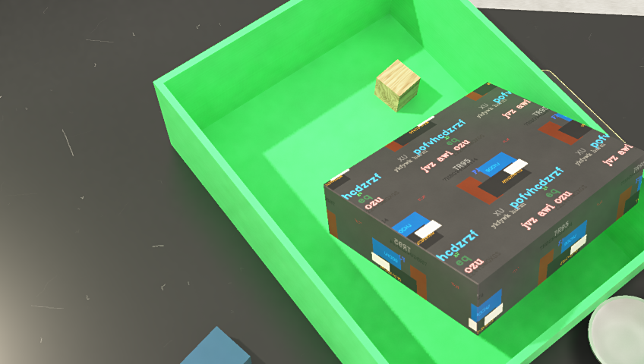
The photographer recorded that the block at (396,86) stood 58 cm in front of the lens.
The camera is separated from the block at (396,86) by 58 cm.
